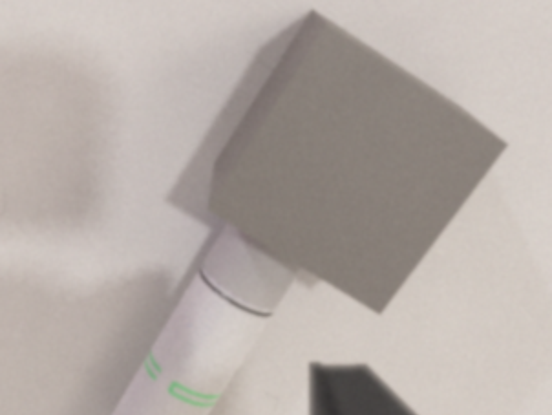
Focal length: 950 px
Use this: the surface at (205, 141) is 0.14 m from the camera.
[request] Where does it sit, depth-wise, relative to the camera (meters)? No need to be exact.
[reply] 0.14 m
